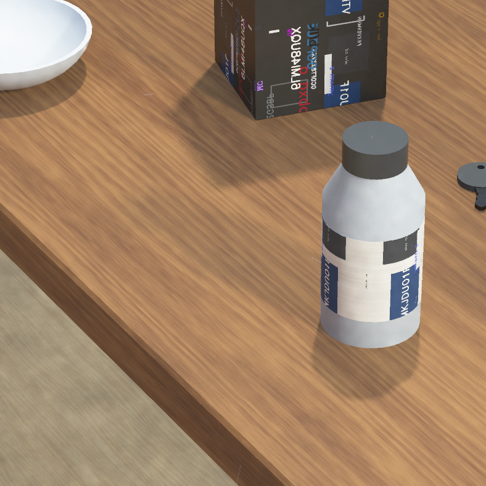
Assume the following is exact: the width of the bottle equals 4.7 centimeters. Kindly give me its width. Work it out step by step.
Physical span = 4.7 cm (as stated)
There's nothing to calculate: the width is 4.7 cm.
